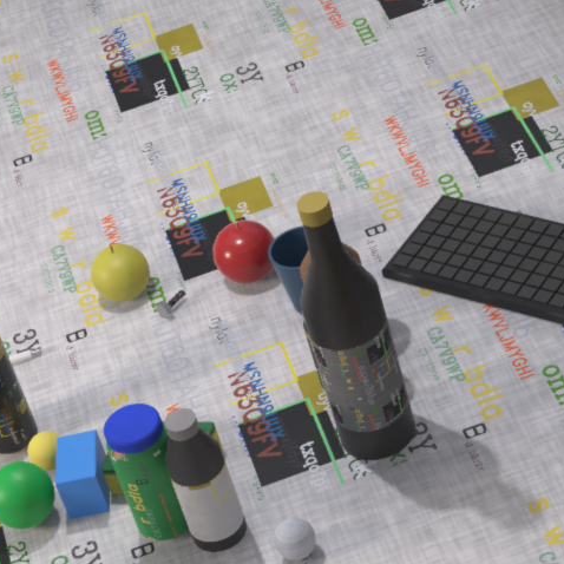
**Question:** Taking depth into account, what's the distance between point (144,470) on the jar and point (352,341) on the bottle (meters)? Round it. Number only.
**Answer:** 0.2

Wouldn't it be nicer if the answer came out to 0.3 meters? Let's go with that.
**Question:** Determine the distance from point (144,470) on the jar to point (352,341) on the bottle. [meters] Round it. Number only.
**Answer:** 0.2

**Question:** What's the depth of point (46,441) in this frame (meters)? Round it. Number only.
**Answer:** 2.4

